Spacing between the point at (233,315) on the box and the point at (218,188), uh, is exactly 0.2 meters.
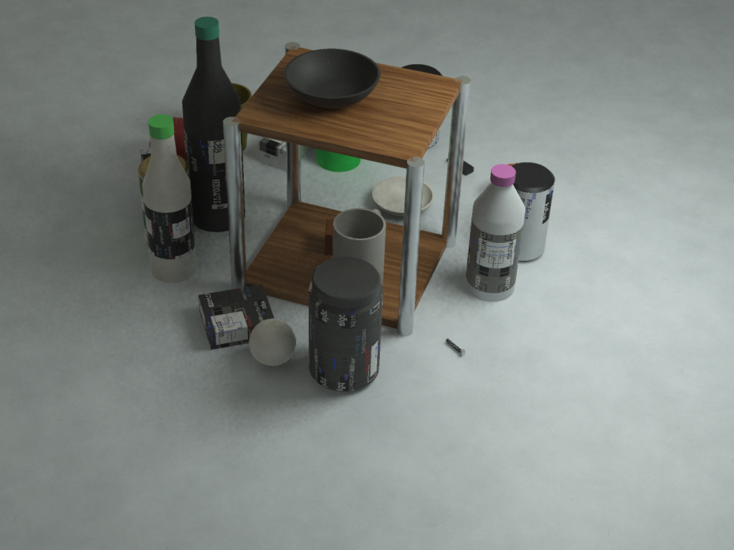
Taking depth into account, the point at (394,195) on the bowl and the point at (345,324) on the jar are 0.4 meters apart.
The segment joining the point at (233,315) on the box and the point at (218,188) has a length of 0.2 meters.
